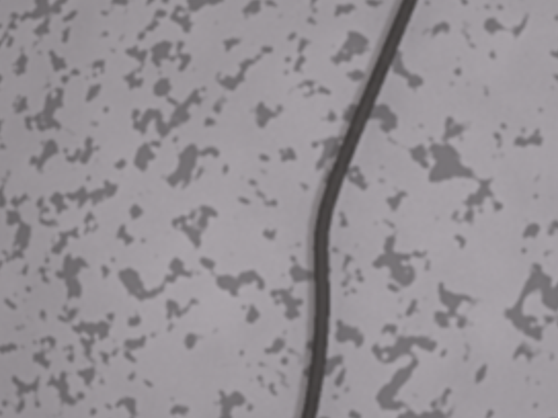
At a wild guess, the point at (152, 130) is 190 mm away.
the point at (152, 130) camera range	171 mm.
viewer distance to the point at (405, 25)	159 mm.
